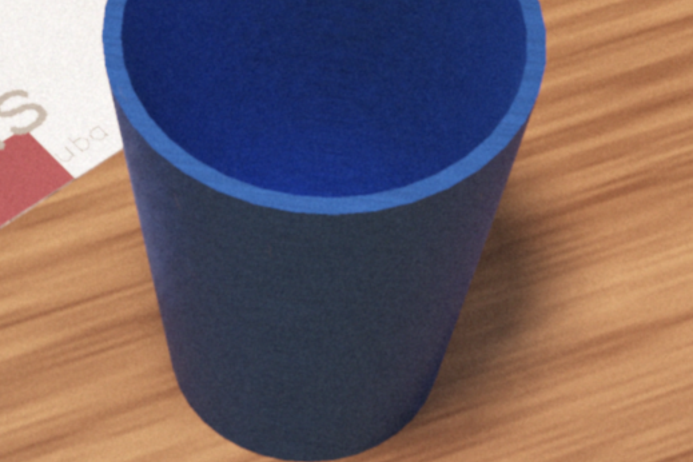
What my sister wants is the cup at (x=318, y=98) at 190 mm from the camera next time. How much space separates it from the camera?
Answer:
The depth is 503 mm.
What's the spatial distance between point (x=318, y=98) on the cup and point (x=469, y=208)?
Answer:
The distance is about 65 mm.
